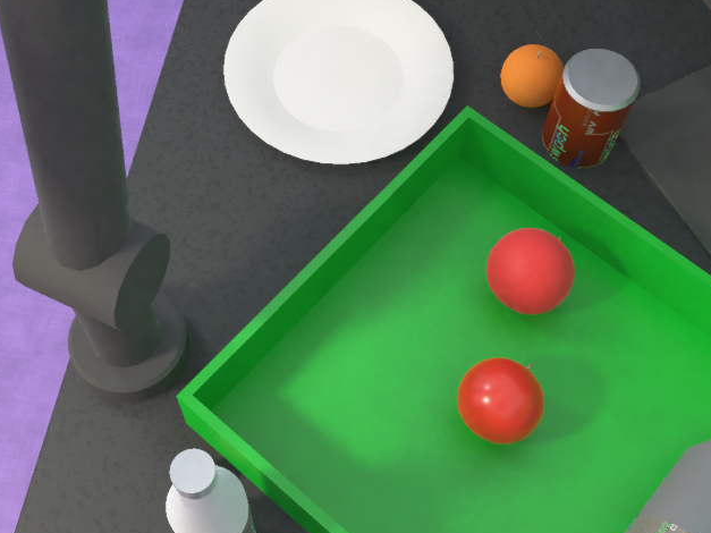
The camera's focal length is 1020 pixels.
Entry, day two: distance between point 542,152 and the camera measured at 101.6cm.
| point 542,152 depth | 101.6cm |
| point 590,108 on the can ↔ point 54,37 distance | 52.9cm |
